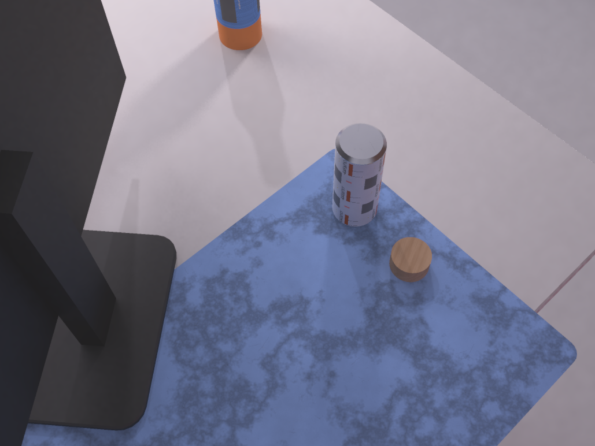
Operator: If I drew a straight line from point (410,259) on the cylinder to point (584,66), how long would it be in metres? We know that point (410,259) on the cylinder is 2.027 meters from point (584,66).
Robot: 2.027 meters
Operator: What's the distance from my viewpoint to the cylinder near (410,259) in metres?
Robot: about 1.094 meters
